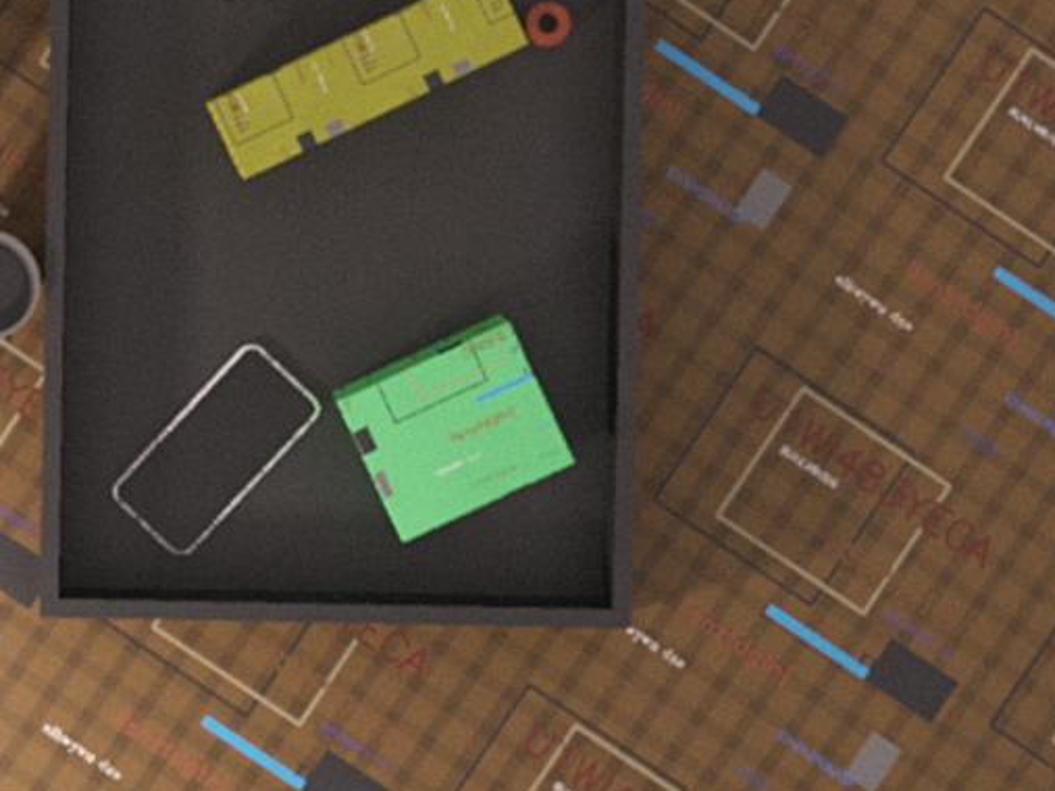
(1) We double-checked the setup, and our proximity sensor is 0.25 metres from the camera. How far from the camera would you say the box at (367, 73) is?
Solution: 2.76 metres
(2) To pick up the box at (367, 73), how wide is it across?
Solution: 0.05 metres
